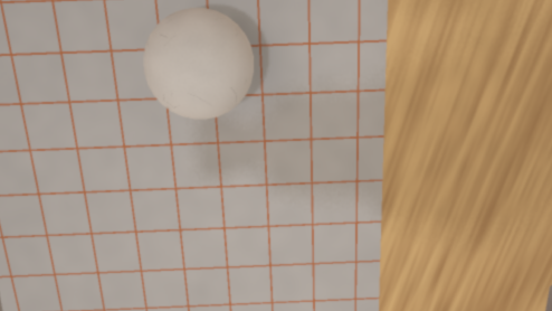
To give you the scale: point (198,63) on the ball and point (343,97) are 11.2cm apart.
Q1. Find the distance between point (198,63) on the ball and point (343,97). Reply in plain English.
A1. Going straight from point (198,63) on the ball to point (343,97) covers 11.2cm.

